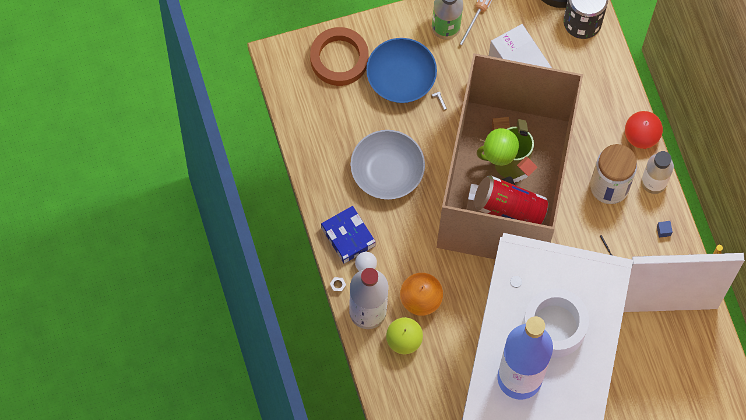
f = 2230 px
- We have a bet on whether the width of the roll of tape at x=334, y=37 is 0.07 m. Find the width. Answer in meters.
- ~0.11 m.
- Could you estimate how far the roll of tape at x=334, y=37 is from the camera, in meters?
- ~4.22 m.
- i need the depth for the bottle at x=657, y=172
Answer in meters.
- ~4.06 m.
